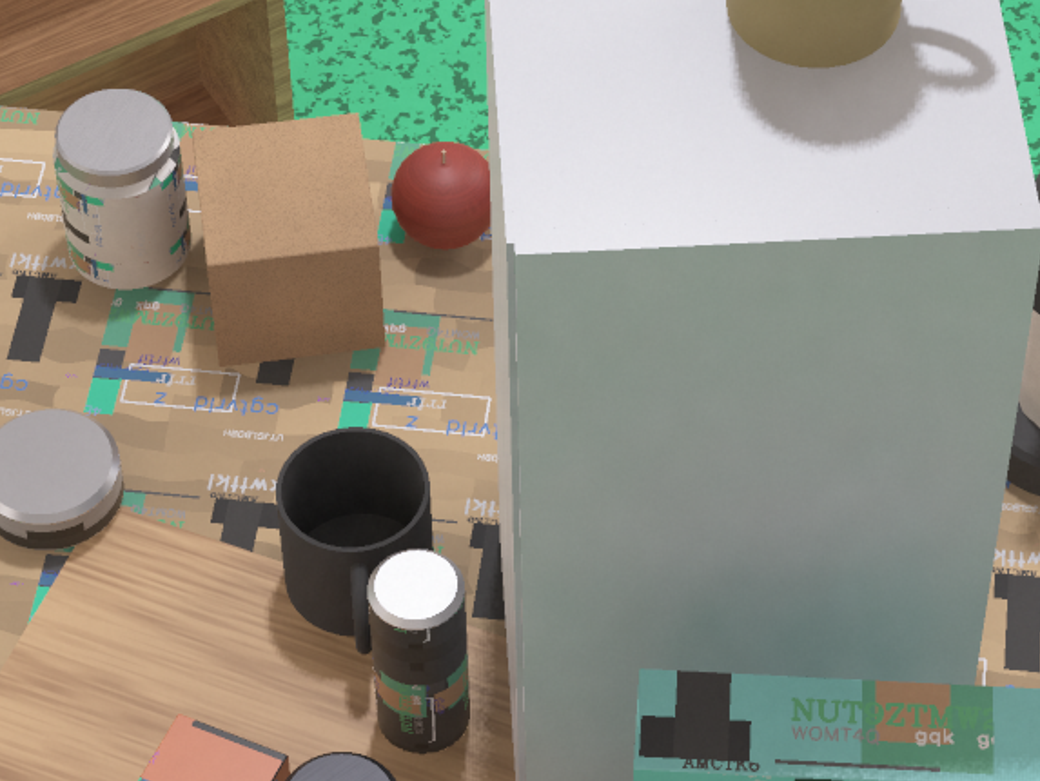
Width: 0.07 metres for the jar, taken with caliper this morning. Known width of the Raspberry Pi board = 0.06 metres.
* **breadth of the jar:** 0.07 metres
